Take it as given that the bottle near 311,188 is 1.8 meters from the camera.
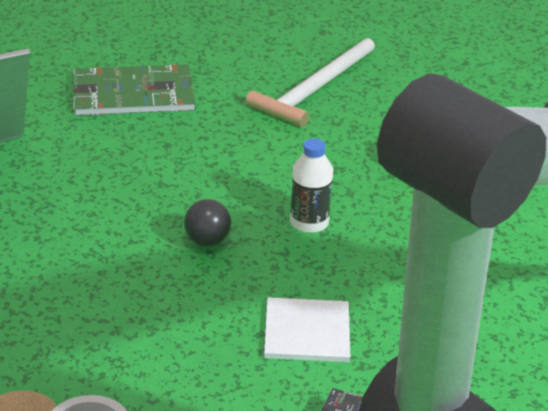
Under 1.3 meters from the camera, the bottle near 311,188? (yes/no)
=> no
